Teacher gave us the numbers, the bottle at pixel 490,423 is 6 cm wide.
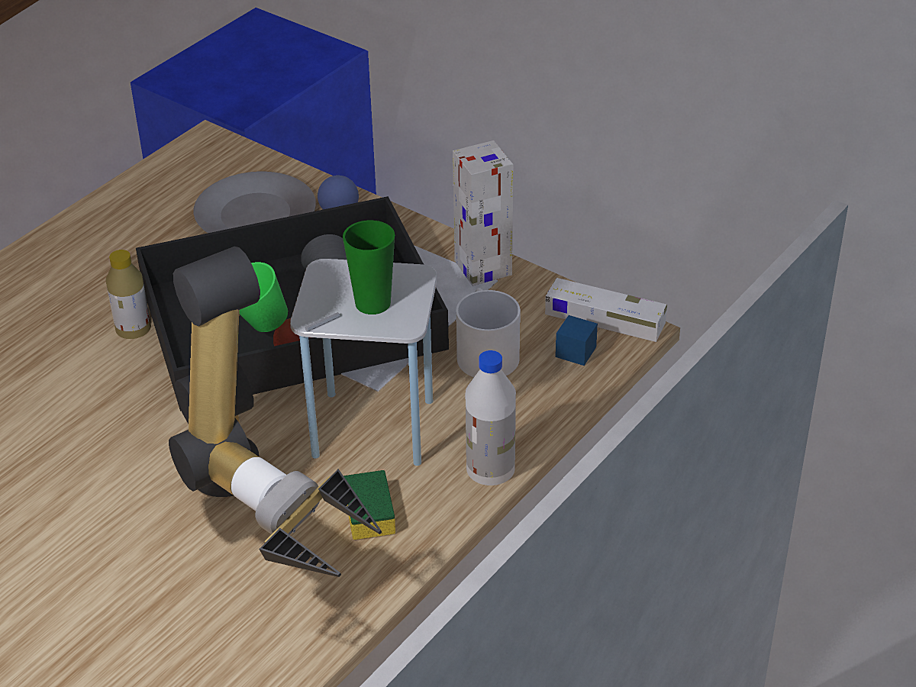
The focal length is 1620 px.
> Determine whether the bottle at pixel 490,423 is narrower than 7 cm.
Yes
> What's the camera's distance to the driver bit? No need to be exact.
195 cm
